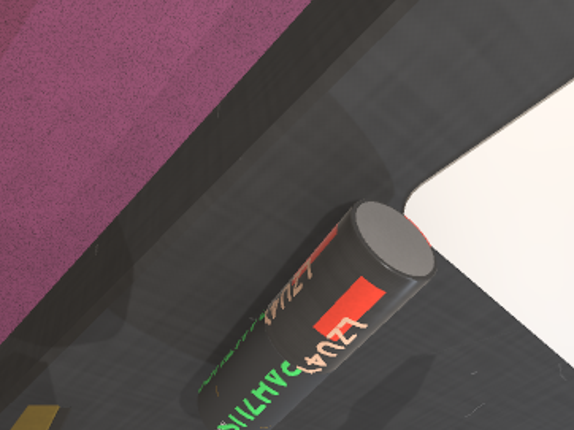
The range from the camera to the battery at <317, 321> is 0.116 m.
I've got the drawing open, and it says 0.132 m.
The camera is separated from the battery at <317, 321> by 0.132 m.
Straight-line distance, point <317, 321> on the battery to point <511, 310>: 0.076 m.
